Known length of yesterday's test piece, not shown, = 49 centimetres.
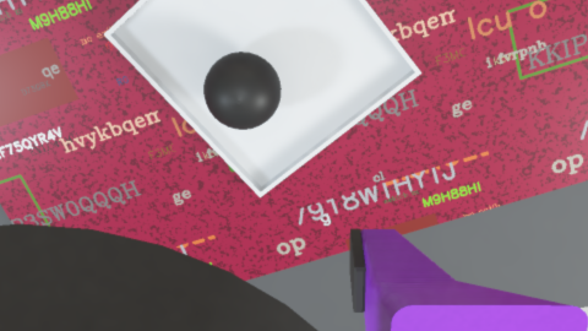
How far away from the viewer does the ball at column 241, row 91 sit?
Roughly 40.6 centimetres
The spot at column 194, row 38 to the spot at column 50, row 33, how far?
Roughly 10.9 centimetres
